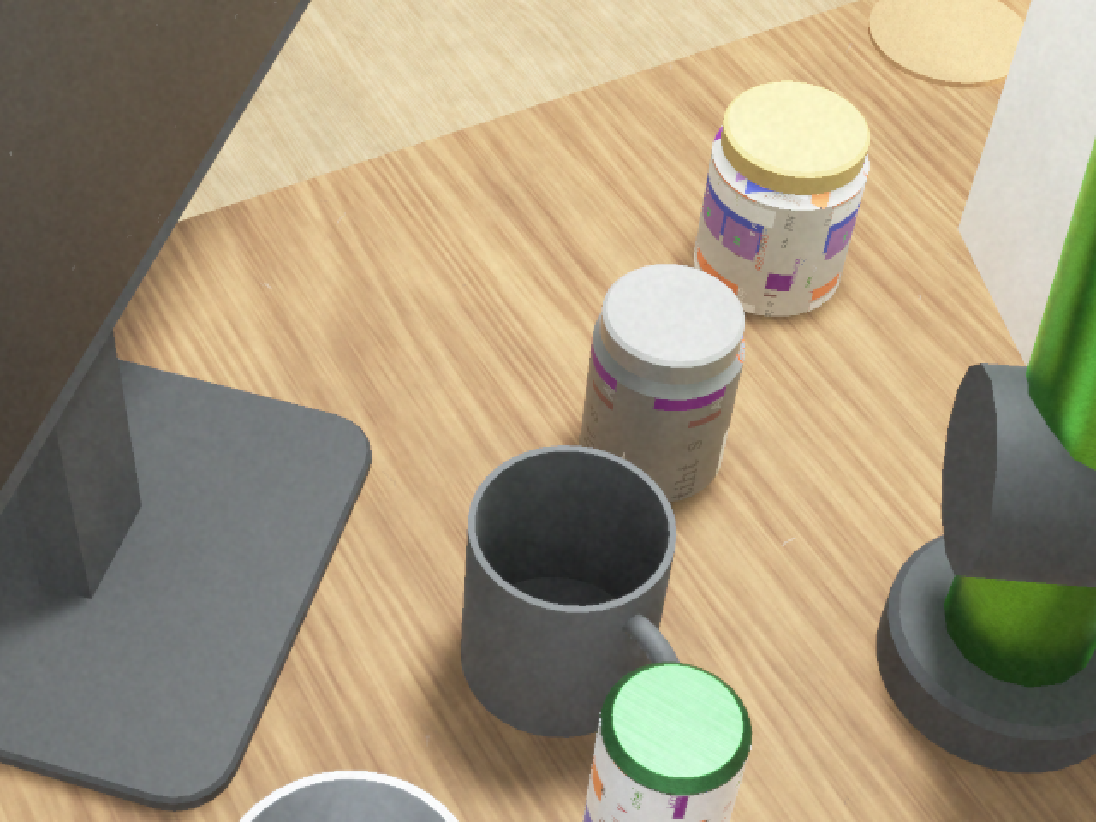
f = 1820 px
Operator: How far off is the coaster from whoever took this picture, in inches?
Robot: 43.4
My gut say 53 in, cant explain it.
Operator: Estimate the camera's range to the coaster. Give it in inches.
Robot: 43.4
